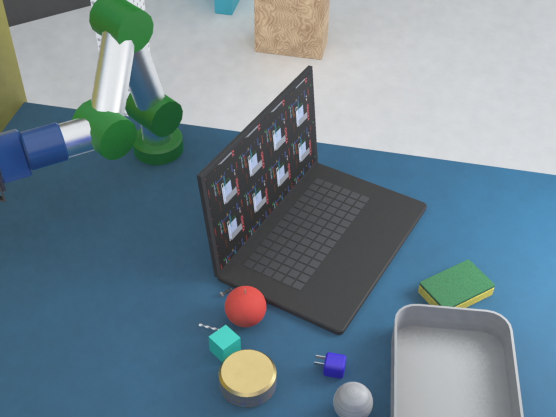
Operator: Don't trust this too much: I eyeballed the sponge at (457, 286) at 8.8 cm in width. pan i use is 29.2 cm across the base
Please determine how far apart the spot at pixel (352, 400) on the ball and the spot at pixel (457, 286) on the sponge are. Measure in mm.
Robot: 305
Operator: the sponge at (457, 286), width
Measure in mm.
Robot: 74
